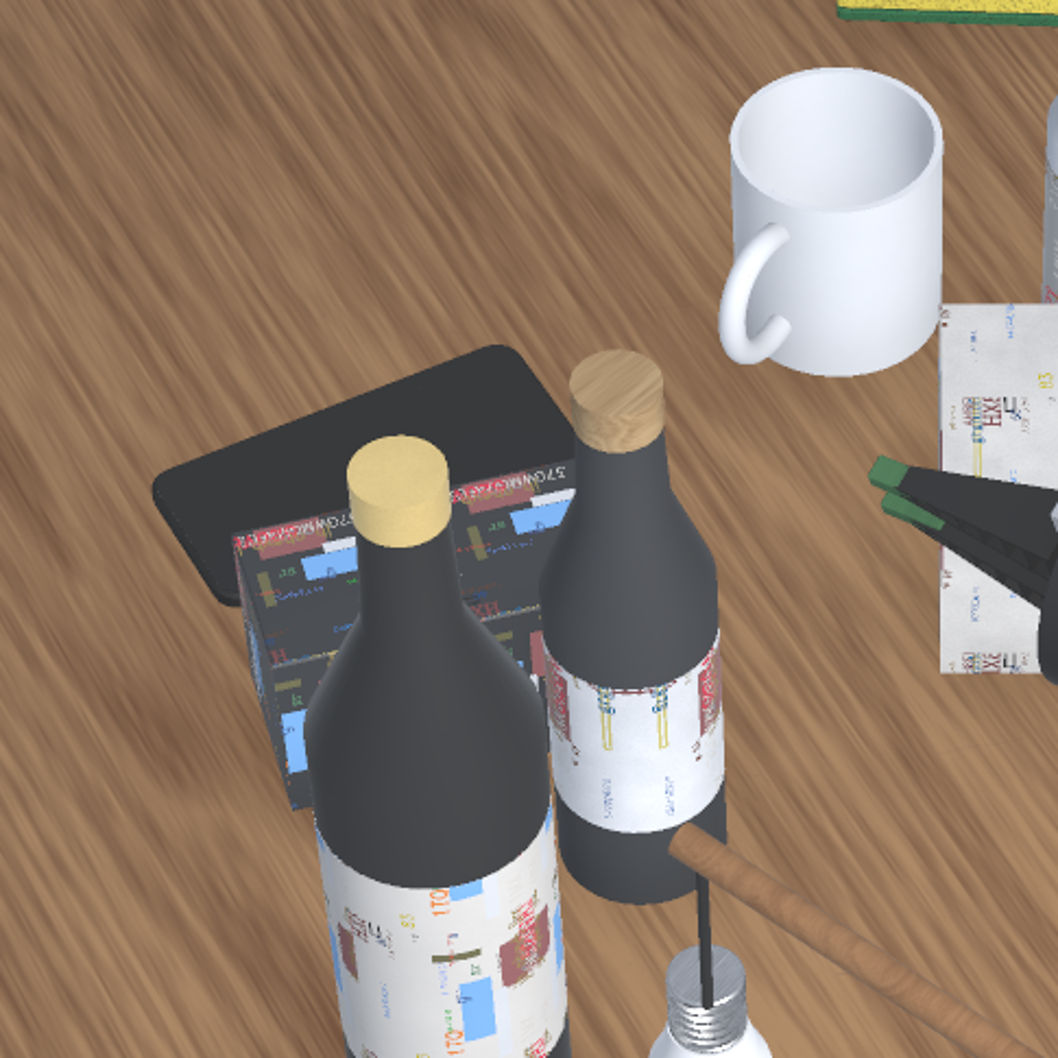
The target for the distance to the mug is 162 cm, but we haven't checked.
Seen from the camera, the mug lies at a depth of 195 cm.
